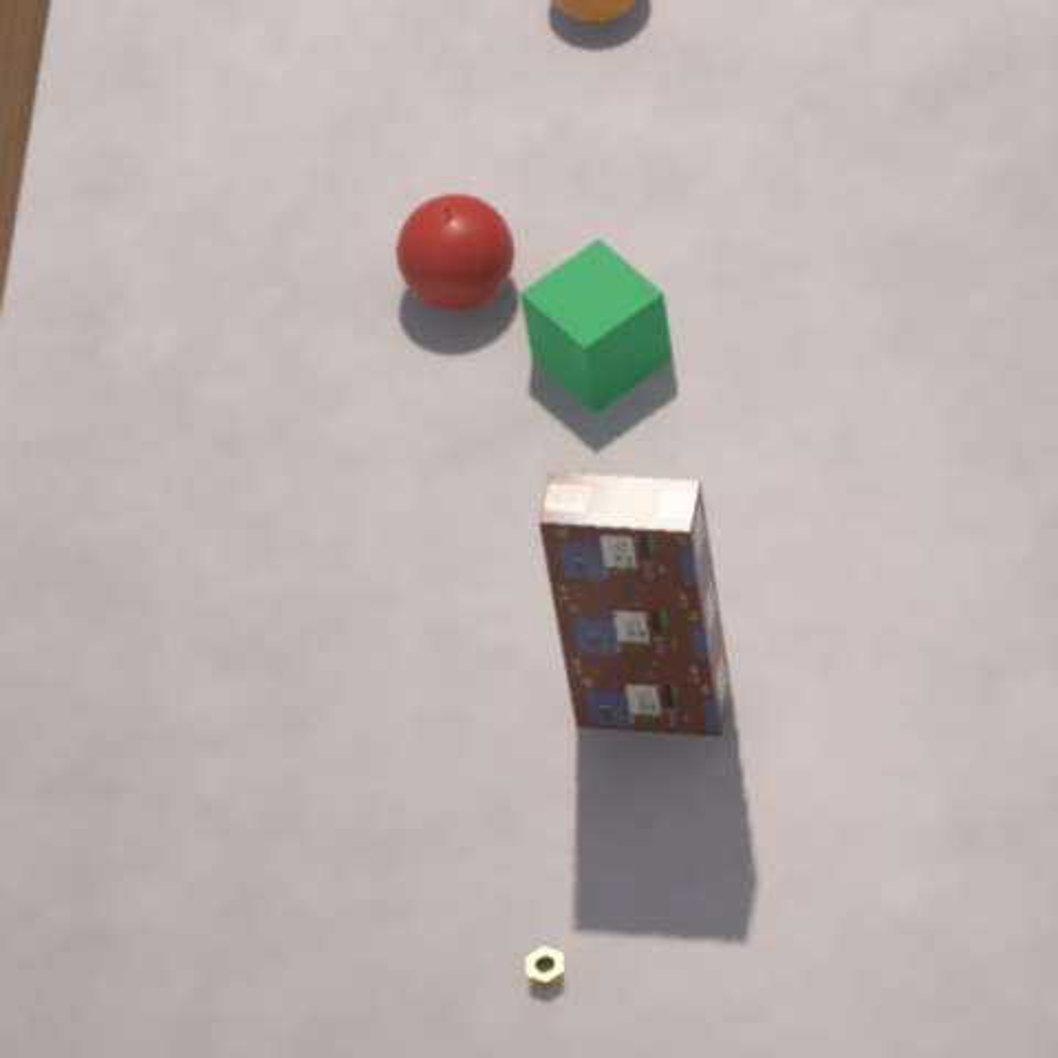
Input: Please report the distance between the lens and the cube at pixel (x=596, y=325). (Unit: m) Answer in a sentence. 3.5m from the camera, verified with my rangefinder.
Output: You said it's 3.5m.
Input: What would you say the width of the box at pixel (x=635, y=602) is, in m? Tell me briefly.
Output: 0.09m
